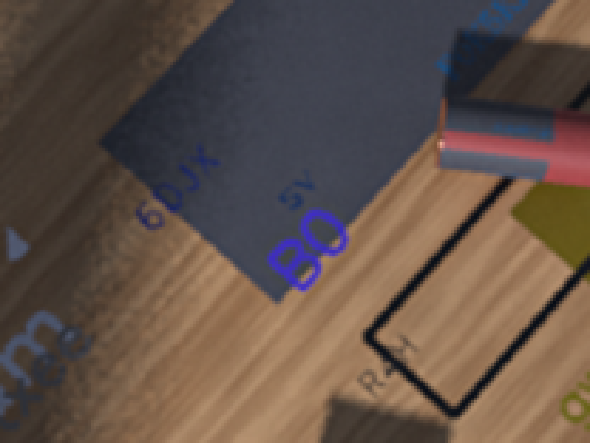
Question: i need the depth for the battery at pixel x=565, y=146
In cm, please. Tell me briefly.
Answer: The distance from the camera to the battery at pixel x=565, y=146 is 38.4 cm.

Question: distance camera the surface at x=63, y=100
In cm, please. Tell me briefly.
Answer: In camera coordinates, the surface at x=63, y=100 has a depth of 40.5 cm.

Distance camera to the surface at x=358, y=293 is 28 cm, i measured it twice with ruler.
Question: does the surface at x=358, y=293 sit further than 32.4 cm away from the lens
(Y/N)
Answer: N.

